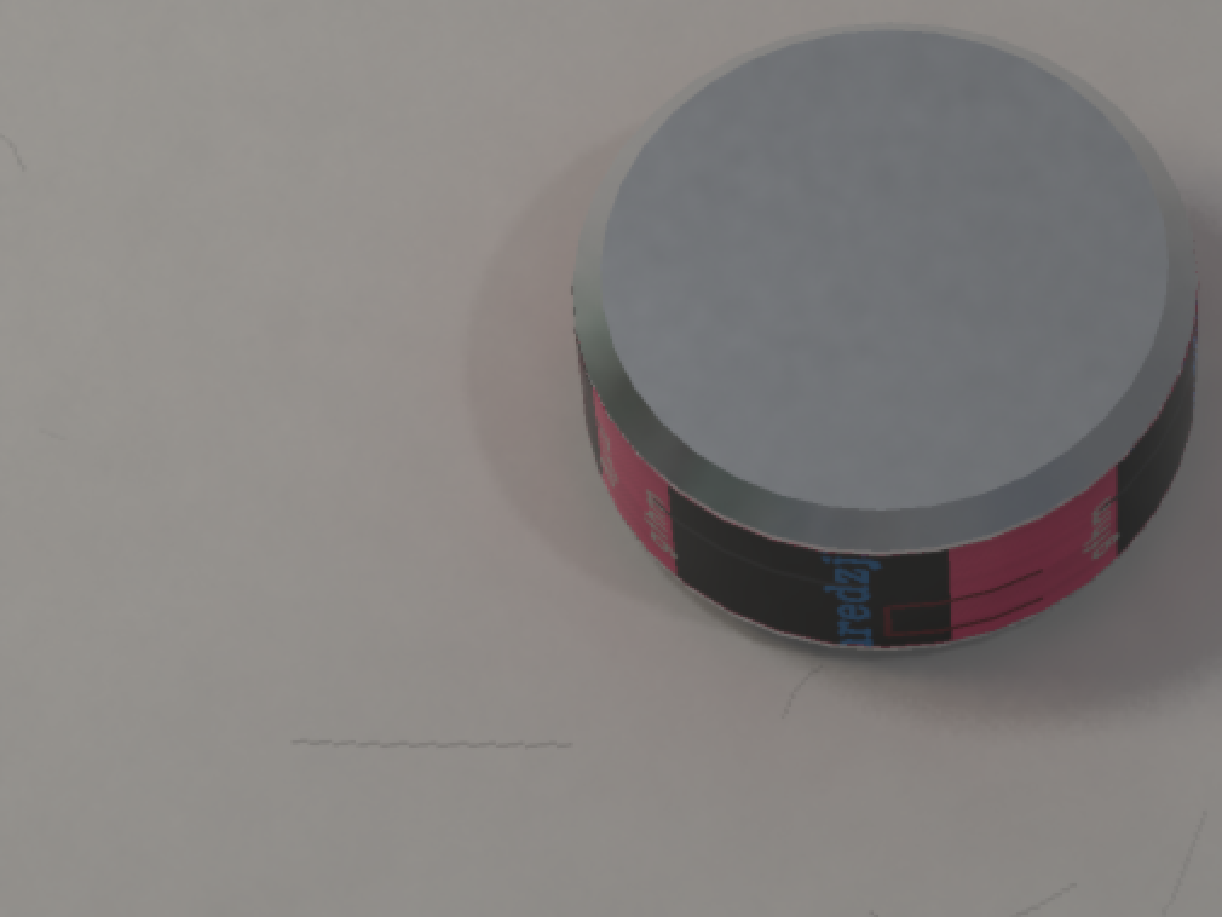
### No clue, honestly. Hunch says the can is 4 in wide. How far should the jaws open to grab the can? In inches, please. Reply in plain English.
Around 3.3 in, I'd say.

